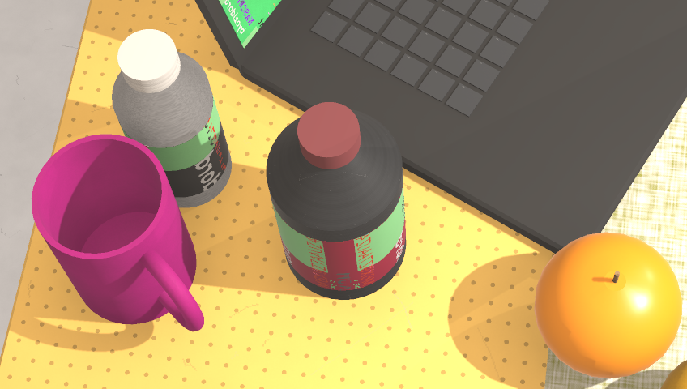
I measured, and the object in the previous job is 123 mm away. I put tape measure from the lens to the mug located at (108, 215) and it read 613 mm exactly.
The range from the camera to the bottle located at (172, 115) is 554 mm.
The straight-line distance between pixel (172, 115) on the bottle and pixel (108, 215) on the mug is 78 mm.
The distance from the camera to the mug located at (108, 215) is 613 mm.
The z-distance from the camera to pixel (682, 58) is 626 mm.
